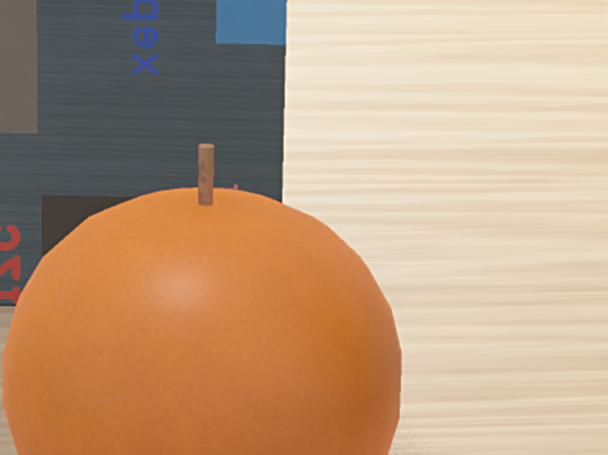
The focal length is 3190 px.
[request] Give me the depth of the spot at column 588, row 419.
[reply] About 0.615 meters
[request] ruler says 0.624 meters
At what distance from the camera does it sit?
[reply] 0.624 meters
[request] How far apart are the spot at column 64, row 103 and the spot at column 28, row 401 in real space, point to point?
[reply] About 0.138 meters
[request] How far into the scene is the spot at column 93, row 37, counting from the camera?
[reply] About 0.655 meters
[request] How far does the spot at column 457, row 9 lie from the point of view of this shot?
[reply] About 0.913 meters
